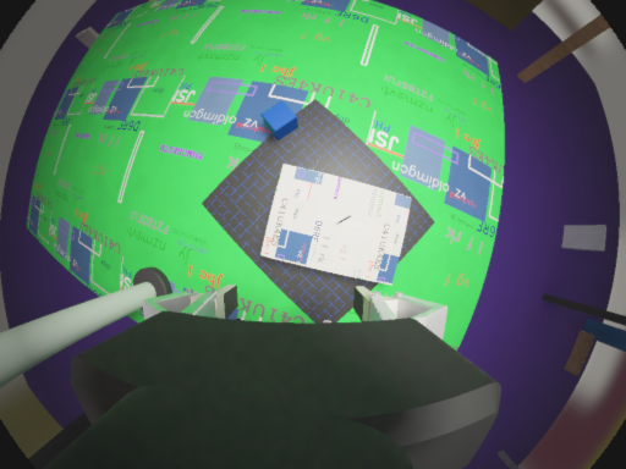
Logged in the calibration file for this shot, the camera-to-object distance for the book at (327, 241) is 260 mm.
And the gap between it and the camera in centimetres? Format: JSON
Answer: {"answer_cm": 26}
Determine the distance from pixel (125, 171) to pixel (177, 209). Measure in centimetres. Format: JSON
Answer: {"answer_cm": 14.2}
